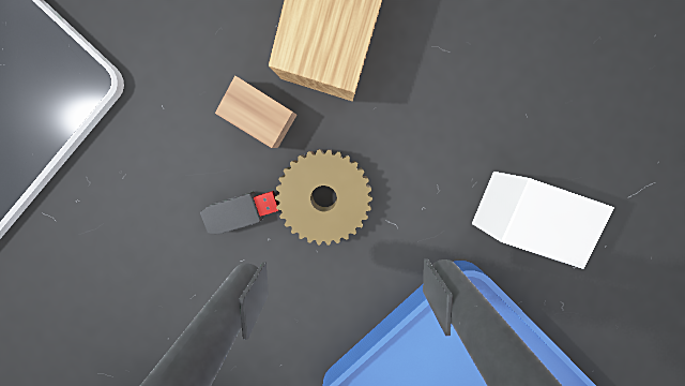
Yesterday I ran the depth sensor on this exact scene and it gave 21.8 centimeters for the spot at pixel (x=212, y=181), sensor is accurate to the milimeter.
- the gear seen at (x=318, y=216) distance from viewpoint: 20.7 centimeters
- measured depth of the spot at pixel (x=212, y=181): 21.8 centimeters
